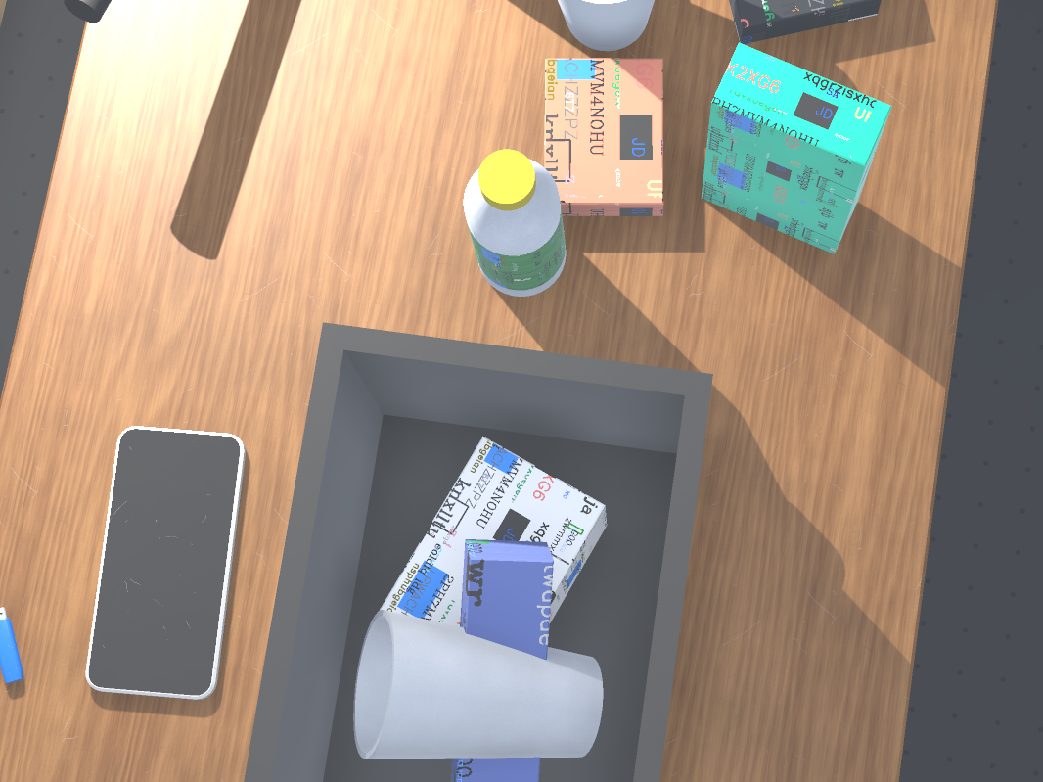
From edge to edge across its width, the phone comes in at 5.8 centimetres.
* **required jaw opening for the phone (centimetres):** 5.8
